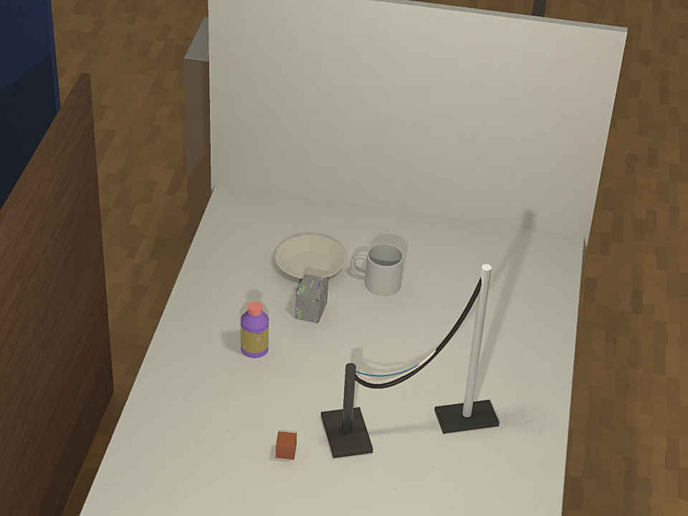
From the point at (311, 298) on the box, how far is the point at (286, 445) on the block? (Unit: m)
about 0.41 meters
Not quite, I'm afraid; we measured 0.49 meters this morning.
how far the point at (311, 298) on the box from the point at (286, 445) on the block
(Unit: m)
0.49 meters
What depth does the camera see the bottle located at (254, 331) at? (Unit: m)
about 3.73 meters
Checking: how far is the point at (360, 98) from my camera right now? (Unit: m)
about 4.07 meters
